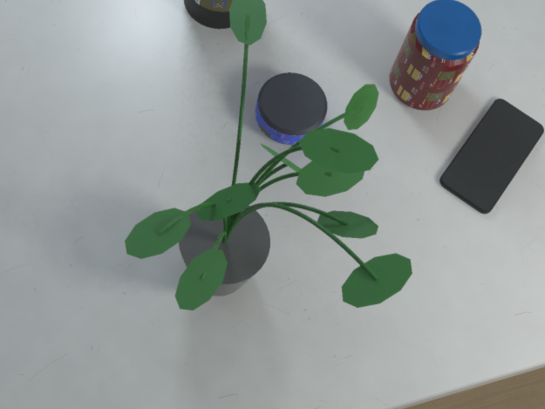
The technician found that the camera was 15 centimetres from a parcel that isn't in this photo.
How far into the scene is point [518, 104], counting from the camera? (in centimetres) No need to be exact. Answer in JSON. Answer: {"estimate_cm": 132}
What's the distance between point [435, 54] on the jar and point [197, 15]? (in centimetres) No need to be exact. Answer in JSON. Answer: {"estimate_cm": 31}
